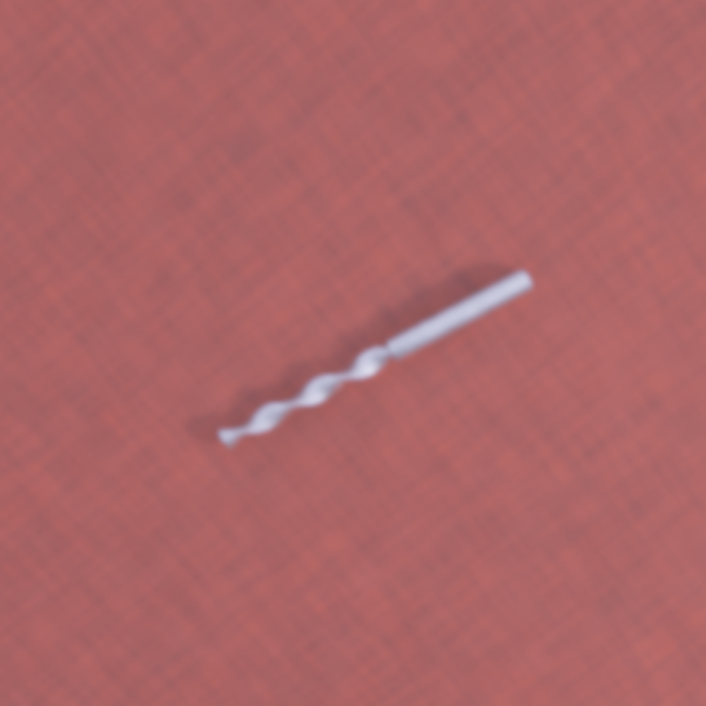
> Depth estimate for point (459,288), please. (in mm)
192 mm
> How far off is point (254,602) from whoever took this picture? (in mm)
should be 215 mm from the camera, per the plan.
200 mm
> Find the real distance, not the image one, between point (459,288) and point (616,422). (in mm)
41 mm
